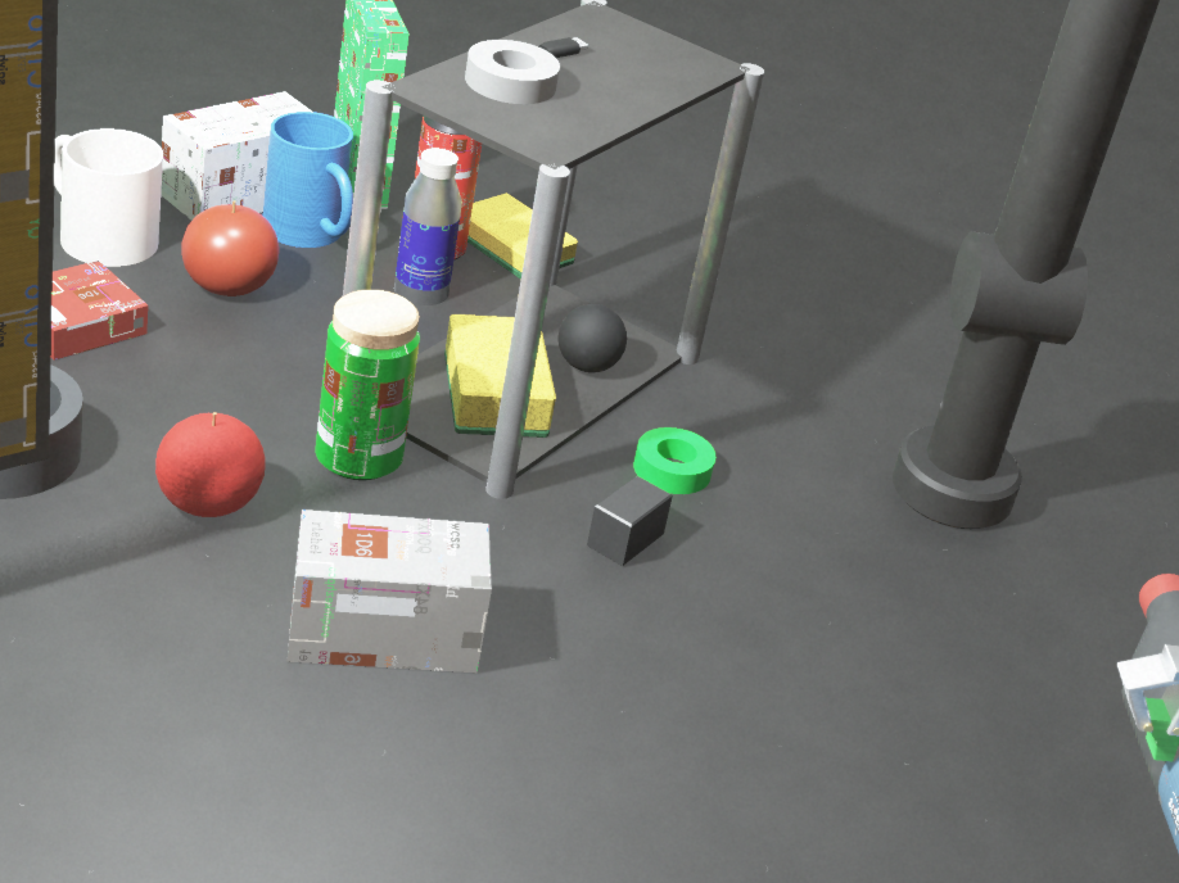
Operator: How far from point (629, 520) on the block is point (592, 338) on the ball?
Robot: 0.22 metres
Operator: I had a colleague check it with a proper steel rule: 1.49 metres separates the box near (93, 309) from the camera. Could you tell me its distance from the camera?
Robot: 1.49 metres
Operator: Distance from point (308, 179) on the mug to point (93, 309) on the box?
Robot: 0.24 metres
